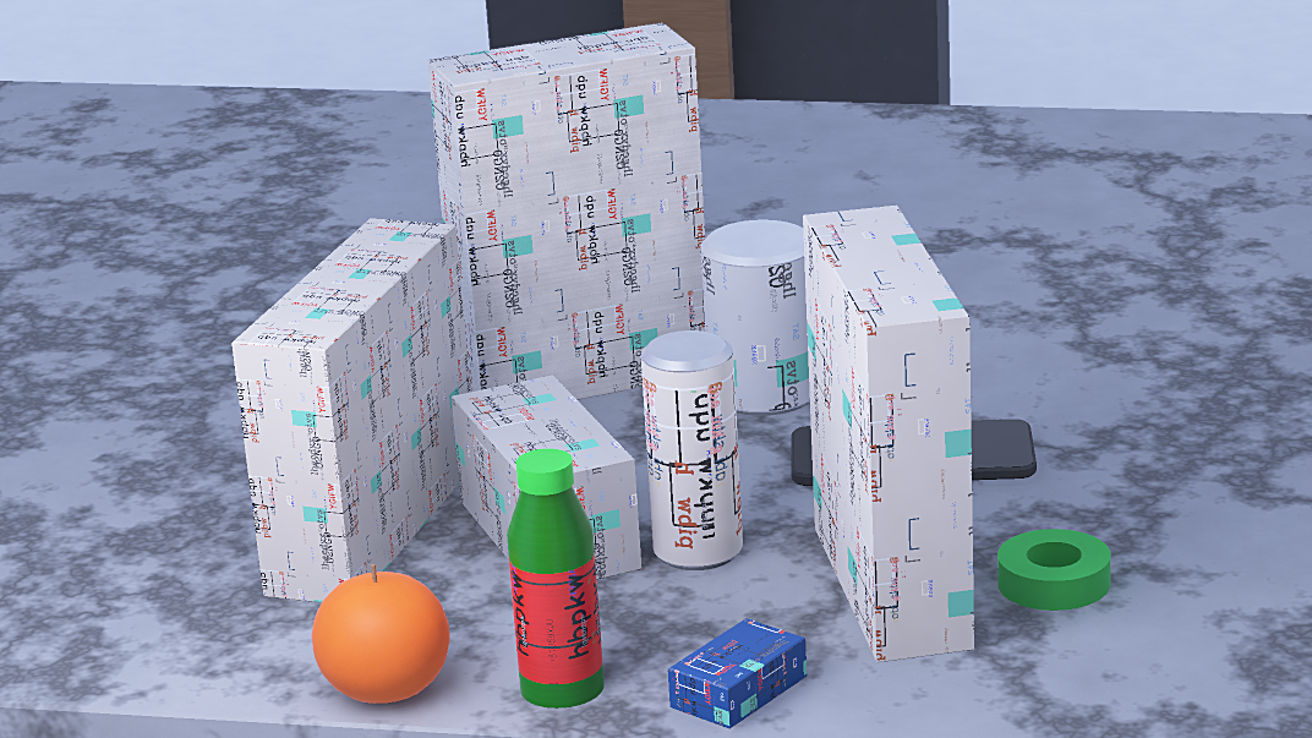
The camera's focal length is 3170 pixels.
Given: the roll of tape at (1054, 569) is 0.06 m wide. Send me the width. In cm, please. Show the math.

Real span = 6.0 cm (as stated)
There's nothing to calculate: the width is 6.0 cm.
